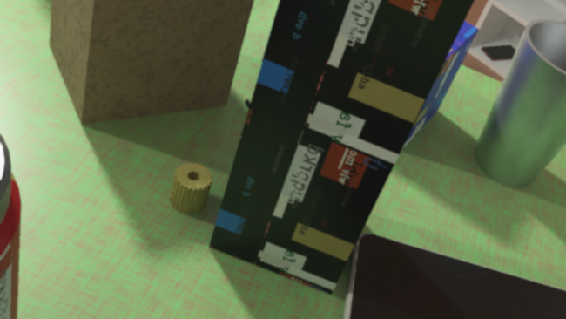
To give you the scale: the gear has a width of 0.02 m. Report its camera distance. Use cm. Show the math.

Physical size: about 2.0 cm (from the question)
Edges: (173, 184), (208, 192)
Size in pixels = sqrt((208 - 173)^2 + (192 - 184)^2) = 36 px
Focal length: about 710 px
Depth = focal length * physical size / size in pixels = 710 * 2.0 / 36 = 39.4 cm
